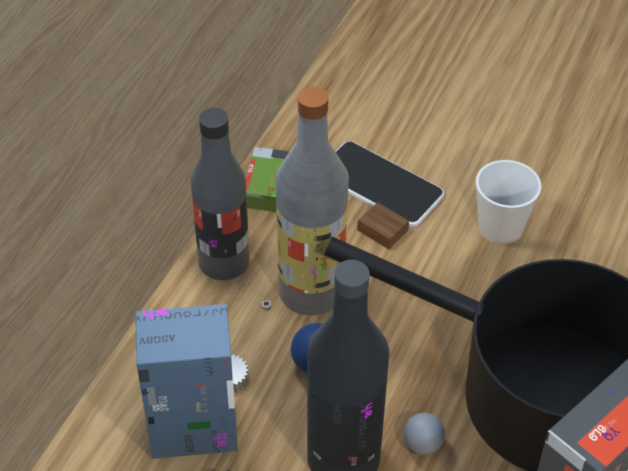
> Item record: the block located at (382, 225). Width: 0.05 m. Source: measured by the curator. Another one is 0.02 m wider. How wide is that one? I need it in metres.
It works out to 0.07 m.
